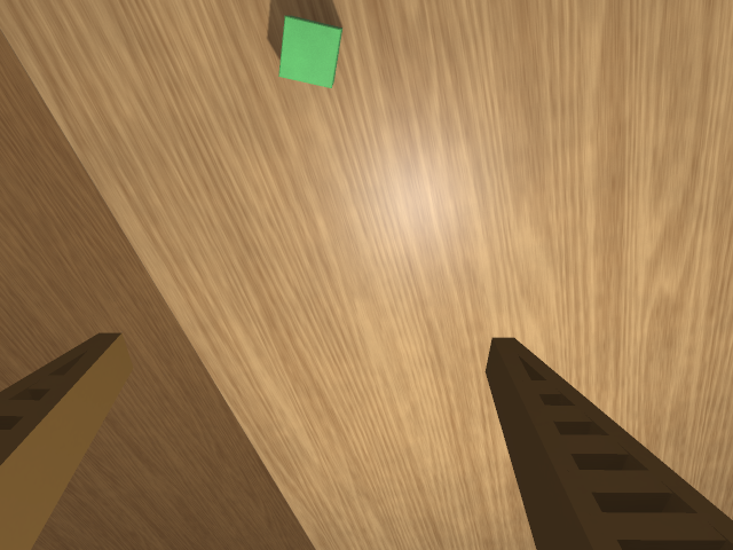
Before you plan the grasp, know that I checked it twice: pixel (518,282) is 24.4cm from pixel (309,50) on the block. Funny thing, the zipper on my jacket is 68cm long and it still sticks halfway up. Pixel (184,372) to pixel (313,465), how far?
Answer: 78.7cm.
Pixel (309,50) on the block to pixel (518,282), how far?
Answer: 24.4cm.
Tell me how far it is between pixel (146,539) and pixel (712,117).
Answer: 190.4cm.
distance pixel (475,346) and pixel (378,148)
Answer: 20.6cm.
